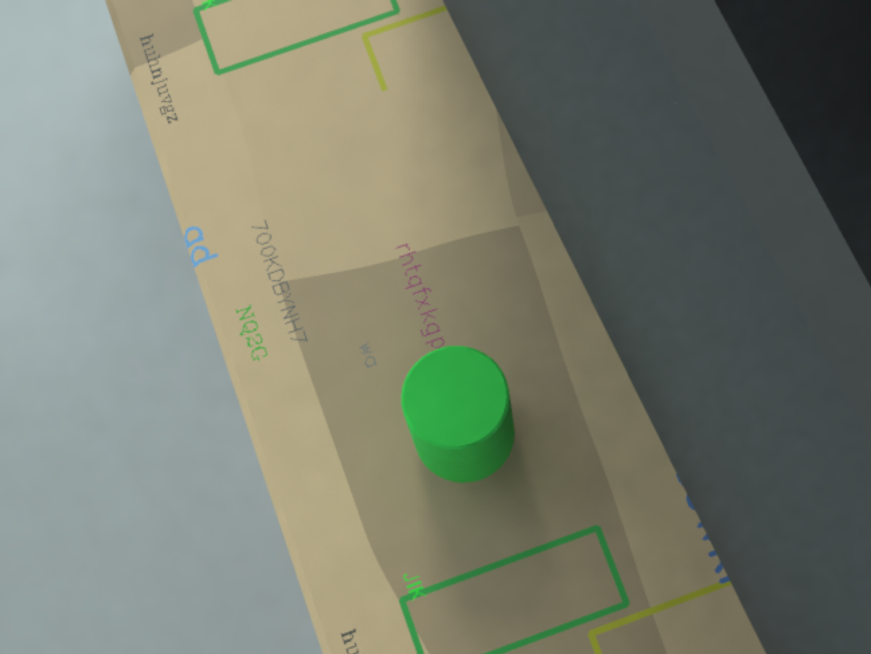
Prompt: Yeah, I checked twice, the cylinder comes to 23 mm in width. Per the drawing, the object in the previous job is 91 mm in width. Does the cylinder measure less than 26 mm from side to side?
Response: Yes.

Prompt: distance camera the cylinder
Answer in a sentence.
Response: The camera is 389 mm from the cylinder.

